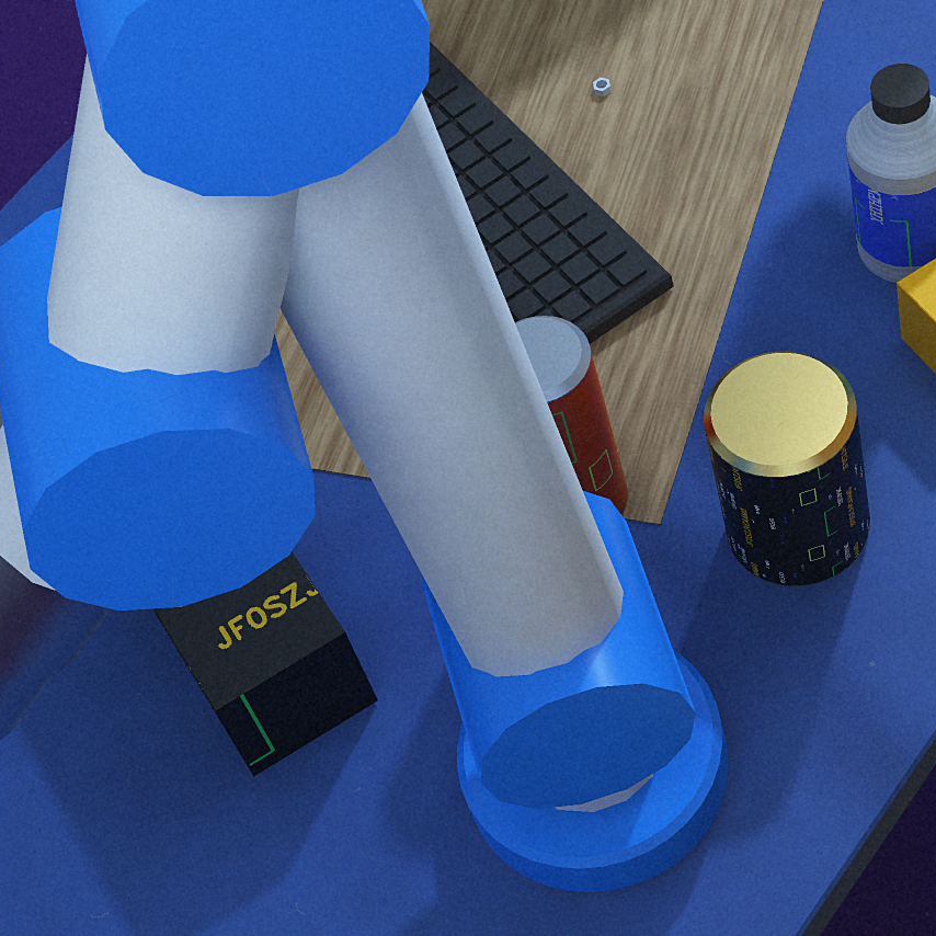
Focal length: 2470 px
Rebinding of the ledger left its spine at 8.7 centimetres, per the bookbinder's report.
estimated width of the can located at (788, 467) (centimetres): 7.1
